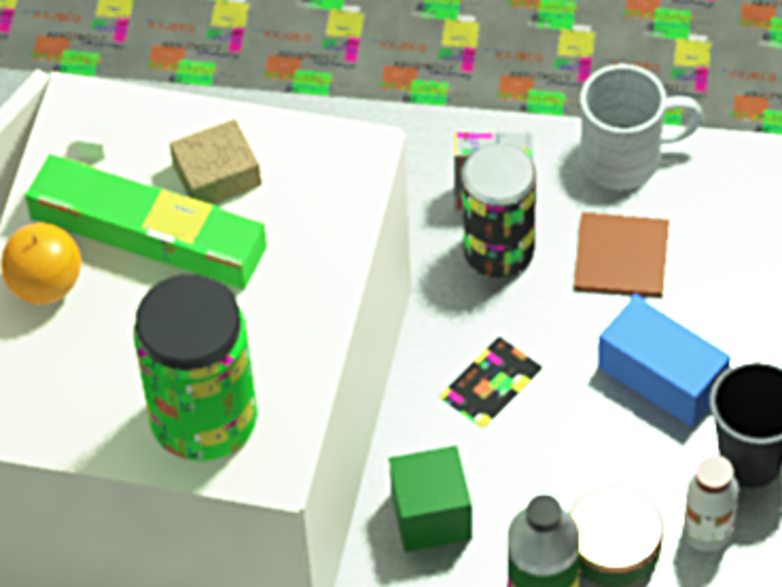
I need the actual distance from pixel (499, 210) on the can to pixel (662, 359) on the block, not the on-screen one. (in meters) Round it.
0.2

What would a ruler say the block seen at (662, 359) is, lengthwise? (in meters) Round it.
0.1

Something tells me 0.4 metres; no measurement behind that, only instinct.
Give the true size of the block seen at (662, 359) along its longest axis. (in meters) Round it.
0.1

